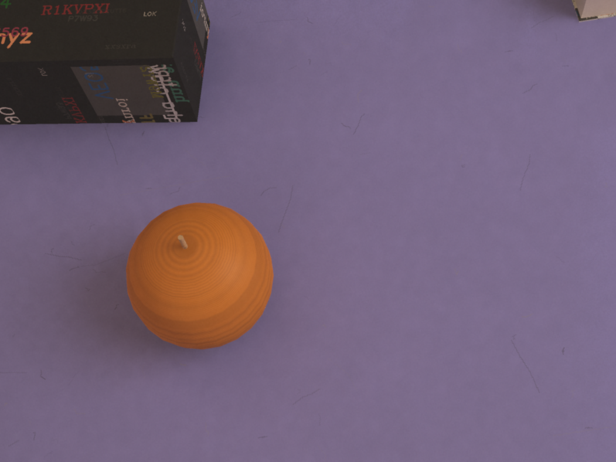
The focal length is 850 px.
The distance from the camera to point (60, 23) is 47.9 centimeters.
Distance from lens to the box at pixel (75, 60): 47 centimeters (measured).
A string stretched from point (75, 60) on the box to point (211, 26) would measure 11.5 centimeters.
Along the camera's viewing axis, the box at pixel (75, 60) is 47 centimeters out.
